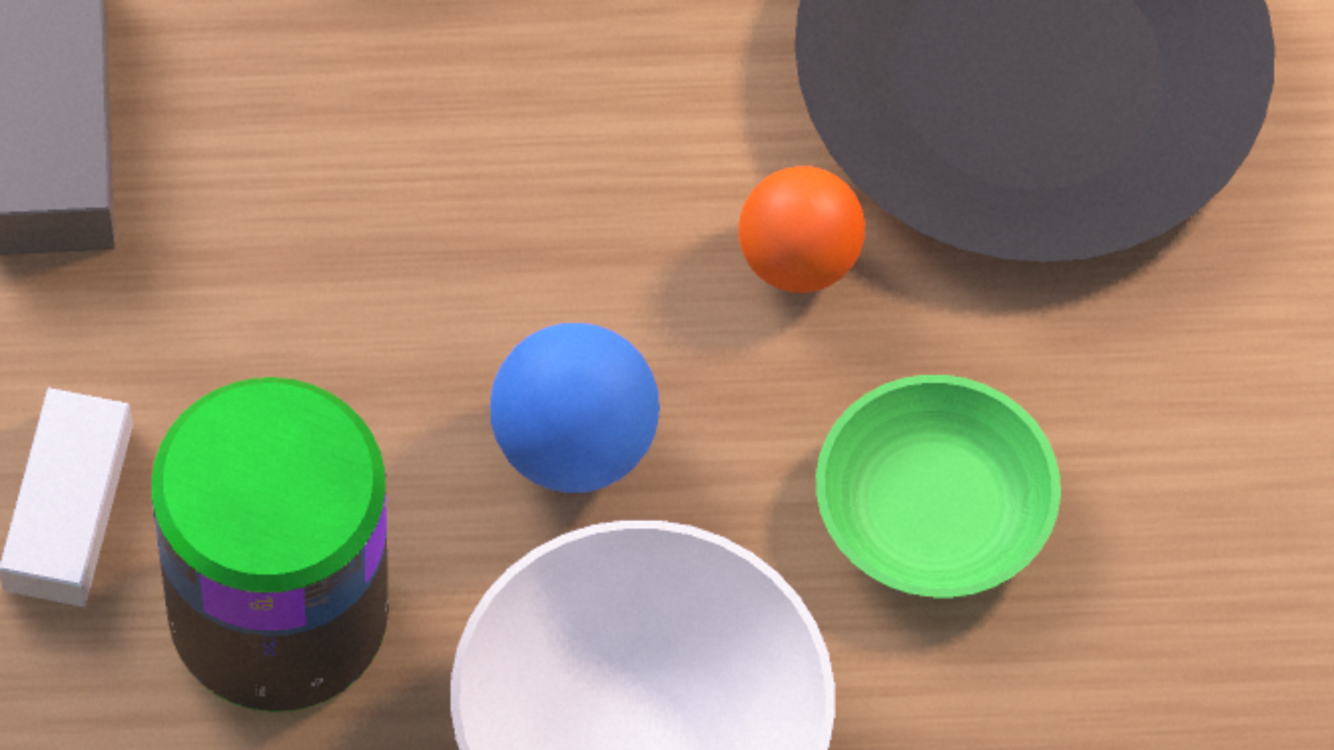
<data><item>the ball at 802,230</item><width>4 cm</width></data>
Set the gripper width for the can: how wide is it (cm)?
7

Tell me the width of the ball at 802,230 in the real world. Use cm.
4

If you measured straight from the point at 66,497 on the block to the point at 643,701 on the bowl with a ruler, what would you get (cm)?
20

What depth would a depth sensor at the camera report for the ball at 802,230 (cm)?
152

